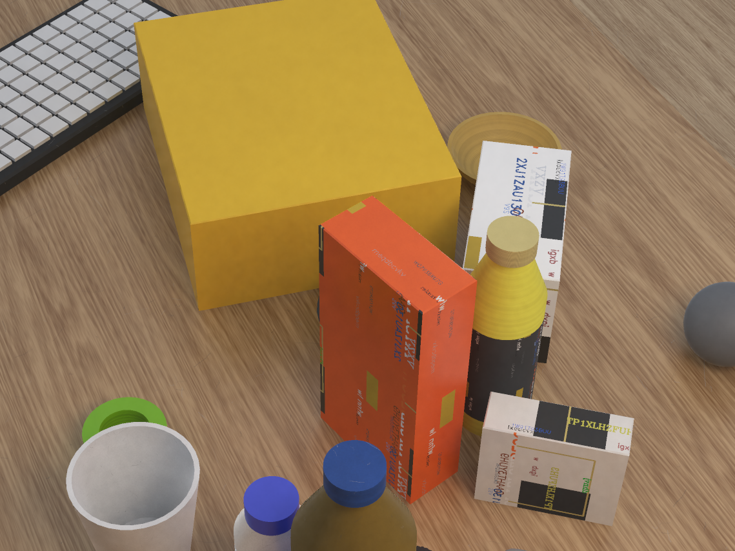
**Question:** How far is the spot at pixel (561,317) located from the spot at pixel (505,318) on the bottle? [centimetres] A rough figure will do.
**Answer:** 16 cm

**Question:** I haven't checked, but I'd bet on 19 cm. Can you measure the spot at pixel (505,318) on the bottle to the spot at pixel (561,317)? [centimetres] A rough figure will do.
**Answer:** 16 cm

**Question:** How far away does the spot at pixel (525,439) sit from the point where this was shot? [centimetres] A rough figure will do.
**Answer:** 83 cm

